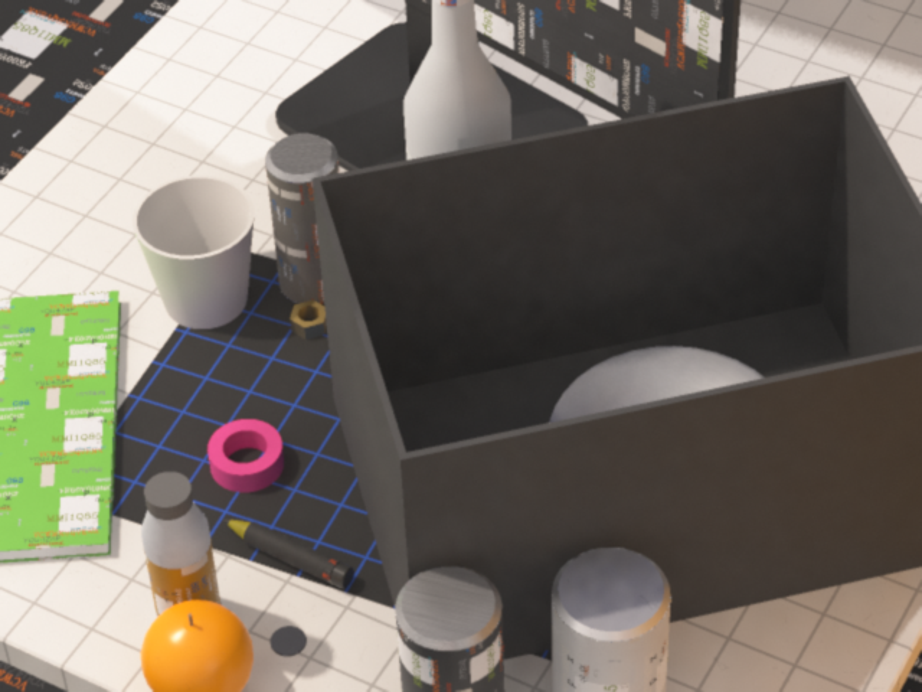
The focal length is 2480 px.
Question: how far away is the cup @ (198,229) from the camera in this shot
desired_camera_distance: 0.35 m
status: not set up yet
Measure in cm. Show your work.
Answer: True size ~ 11.4 cm
Edge pixels: (193, 176), (193, 327)
Apparent size = 327 - 176 = 151 px
Depth = focal length * true size / apparent size = 2480 * 11.4 / 151 = 187.2 cm
